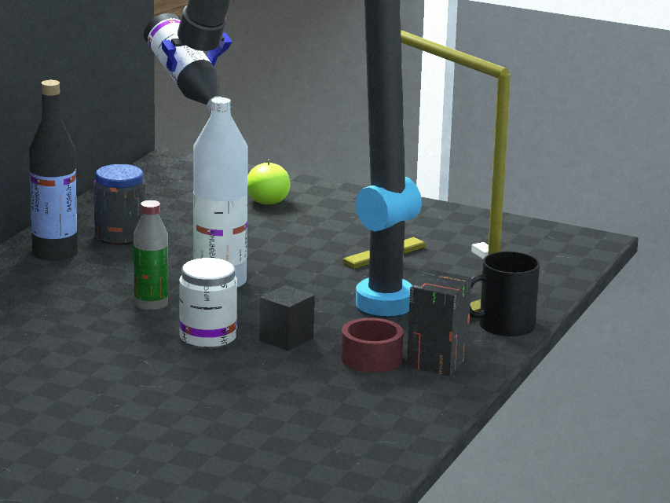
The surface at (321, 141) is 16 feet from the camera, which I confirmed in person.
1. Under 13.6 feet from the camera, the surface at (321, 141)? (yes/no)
no
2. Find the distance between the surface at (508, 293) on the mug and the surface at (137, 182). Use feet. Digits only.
1.7
